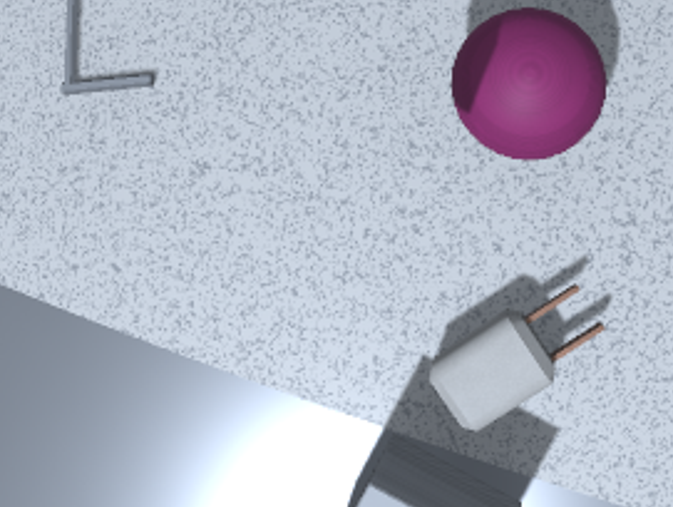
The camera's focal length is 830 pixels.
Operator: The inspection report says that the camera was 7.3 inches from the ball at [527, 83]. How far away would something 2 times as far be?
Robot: 14.6 inches
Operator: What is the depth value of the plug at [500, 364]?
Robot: 8.3 inches
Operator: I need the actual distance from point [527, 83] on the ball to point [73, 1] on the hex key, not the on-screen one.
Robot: 5.8 inches
